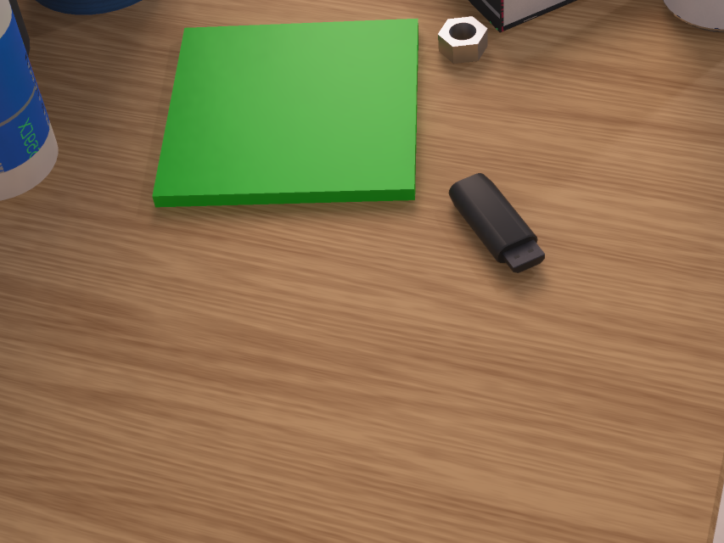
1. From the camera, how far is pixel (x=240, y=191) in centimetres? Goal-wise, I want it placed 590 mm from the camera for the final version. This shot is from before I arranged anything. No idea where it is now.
~57 centimetres
